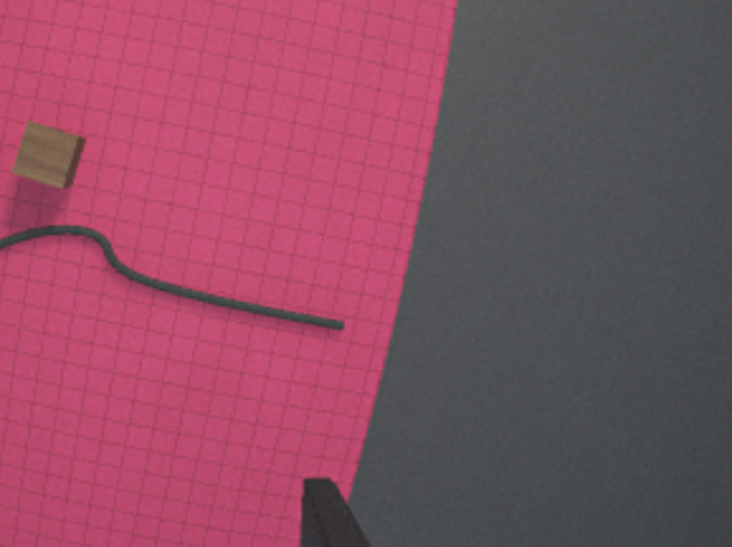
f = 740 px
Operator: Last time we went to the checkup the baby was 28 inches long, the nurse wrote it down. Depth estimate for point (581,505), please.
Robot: roughly 51.3 inches
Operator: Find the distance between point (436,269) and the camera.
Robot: roughly 46.2 inches
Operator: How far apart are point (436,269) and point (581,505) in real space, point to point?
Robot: roughly 21.2 inches
